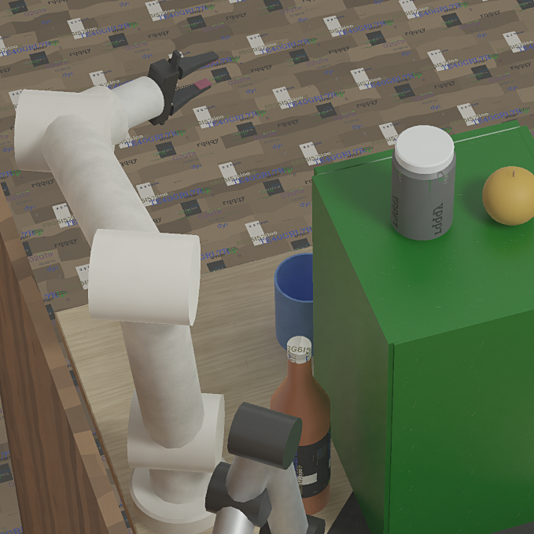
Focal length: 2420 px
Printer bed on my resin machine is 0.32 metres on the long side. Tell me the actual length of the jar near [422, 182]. 0.14 metres.
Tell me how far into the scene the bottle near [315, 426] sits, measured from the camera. 3.02 metres.
